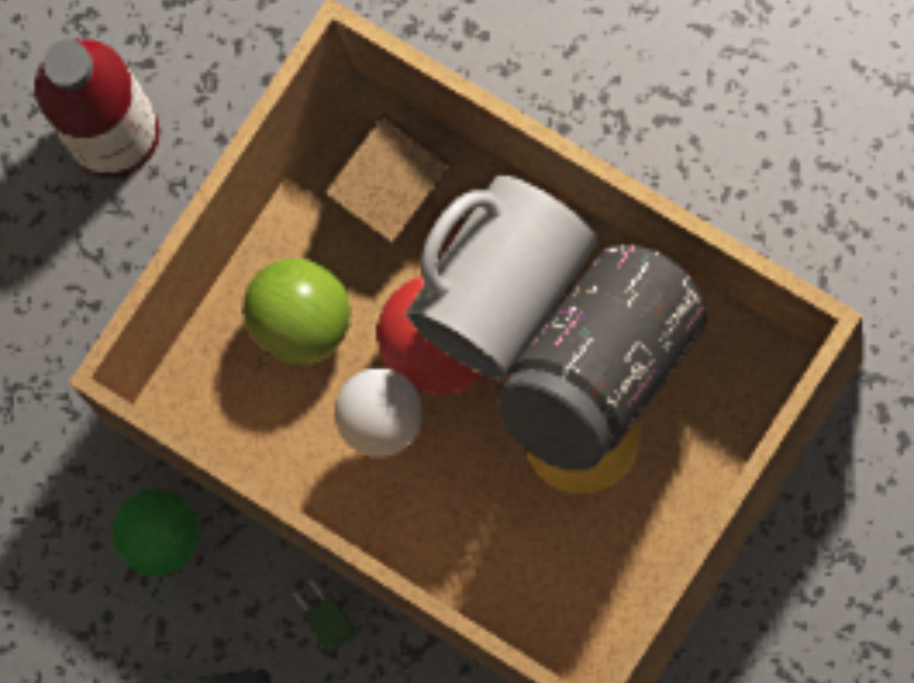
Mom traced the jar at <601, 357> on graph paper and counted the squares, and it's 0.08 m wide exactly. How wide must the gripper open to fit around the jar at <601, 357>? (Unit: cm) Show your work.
Real size: about 8.0 cm, as given
Answer: 8.0 cm
